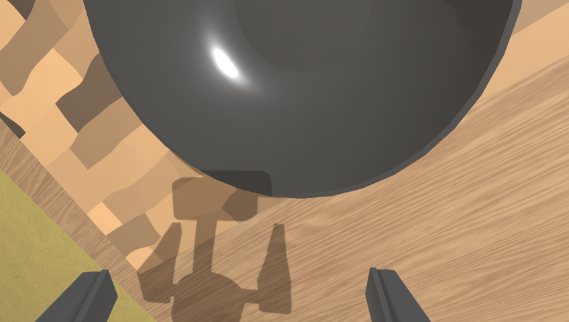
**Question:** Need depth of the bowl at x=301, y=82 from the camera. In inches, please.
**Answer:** 8.6

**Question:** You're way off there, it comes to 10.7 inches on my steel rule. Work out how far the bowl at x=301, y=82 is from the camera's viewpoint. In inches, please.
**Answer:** 10.7

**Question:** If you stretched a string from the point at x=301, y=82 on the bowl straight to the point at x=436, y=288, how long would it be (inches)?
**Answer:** 8.9

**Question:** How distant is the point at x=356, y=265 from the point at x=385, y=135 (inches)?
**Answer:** 6.4

